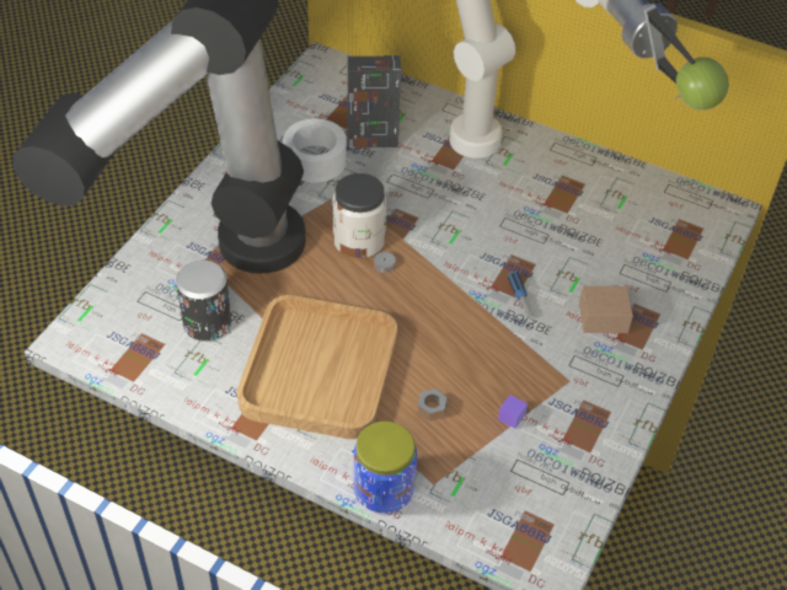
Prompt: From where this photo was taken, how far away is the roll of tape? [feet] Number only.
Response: 6.9

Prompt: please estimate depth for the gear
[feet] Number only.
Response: 6.4

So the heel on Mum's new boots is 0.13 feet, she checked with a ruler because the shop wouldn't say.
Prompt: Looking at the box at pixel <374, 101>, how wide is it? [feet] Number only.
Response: 0.3

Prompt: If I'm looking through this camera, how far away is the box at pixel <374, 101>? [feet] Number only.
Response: 6.7

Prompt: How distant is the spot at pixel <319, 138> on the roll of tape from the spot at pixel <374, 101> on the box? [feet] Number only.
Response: 0.4

